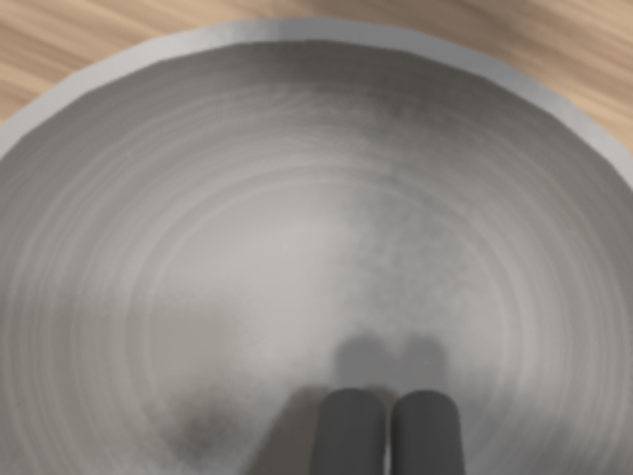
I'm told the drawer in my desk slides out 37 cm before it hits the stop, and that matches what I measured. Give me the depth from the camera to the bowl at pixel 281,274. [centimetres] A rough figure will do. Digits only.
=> 14
